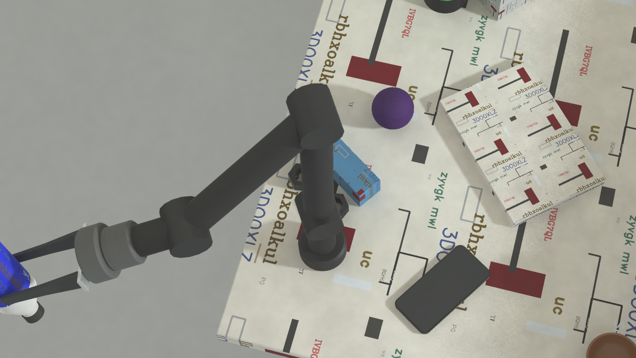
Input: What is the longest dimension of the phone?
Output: Approximately 0.15 m.
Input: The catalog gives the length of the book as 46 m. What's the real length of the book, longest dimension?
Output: I think there's been a mix-up: it looks like 0.25 m, not 46 m.
